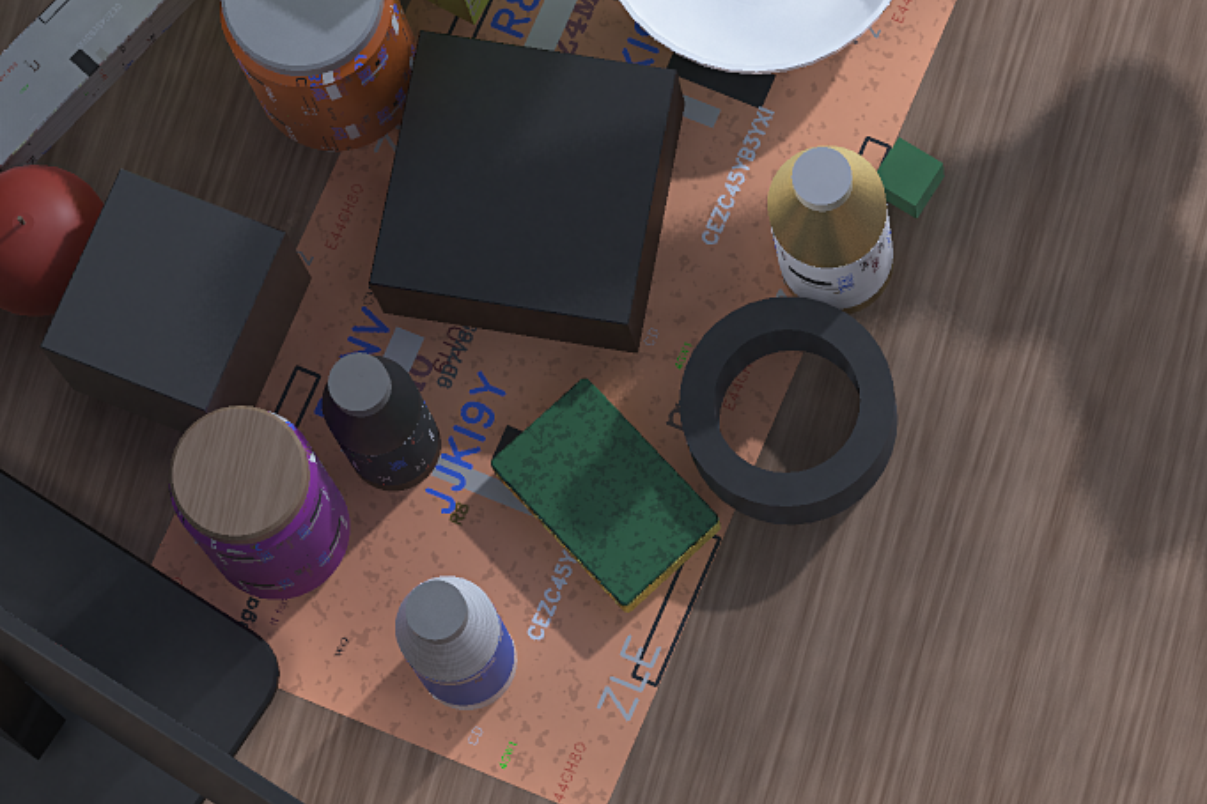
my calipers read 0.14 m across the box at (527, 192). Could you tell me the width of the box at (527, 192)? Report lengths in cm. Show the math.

Real span ≈ 14.0 cm (given)
No estimate is needed, so the answer is 14.0 cm.
